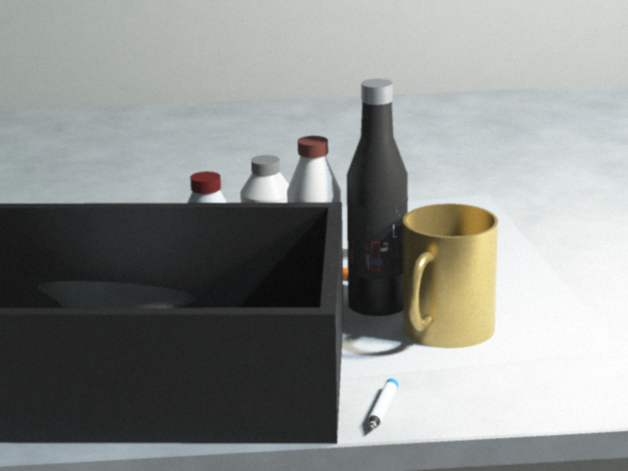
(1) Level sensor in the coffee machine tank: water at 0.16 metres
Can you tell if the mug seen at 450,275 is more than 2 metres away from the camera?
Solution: No
